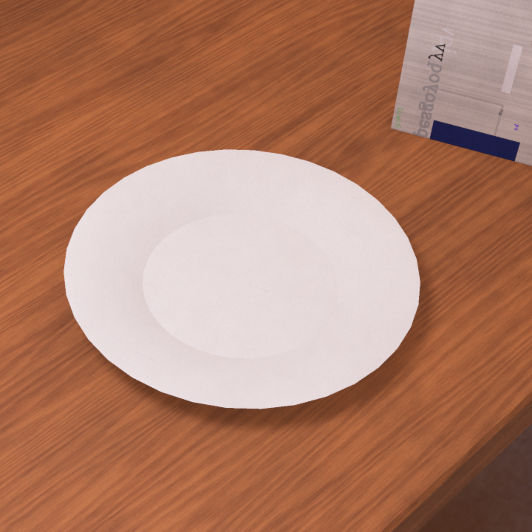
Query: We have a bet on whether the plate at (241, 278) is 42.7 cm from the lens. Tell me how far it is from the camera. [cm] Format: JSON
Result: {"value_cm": 51.6}
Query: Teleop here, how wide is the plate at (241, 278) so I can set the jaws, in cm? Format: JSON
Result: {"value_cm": 15.4}
